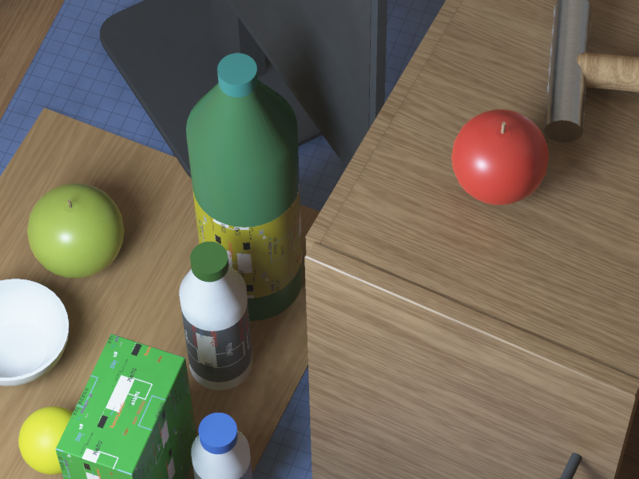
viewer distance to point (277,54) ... 1.71 m.
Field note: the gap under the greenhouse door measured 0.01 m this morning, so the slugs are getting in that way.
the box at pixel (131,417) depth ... 1.54 m.
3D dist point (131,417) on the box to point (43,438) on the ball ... 0.14 m.
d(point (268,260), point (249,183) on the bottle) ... 0.12 m.
